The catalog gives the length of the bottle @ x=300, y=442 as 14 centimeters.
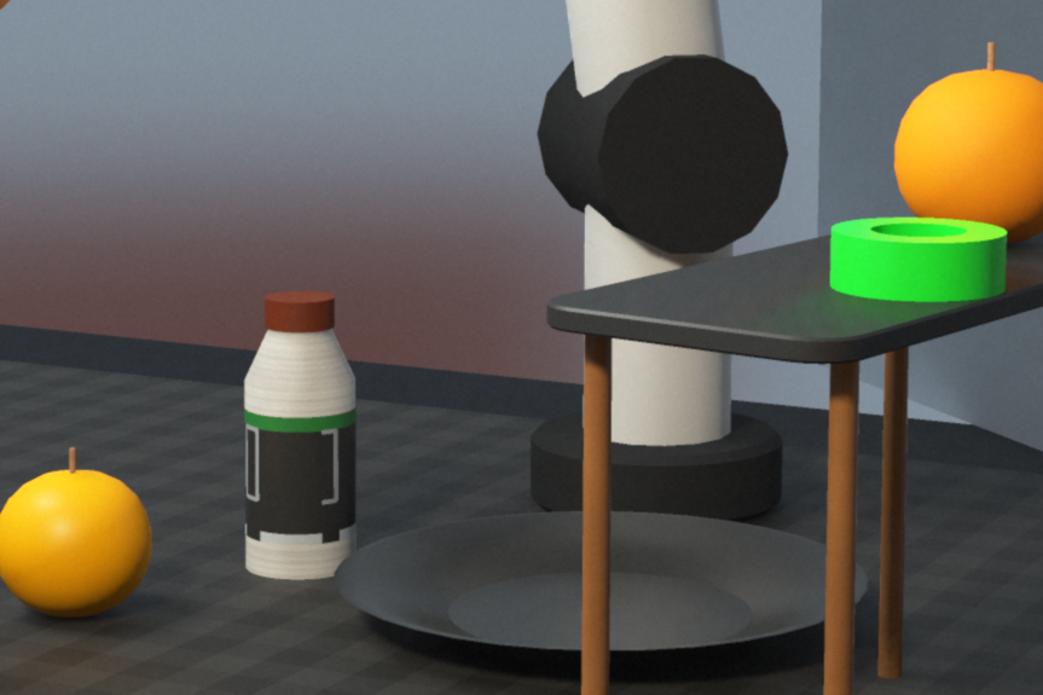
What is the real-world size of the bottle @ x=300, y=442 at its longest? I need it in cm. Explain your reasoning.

Physical span = 14.0 cm (your figure)
There's nothing to calculate: the length is 14.0 cm.
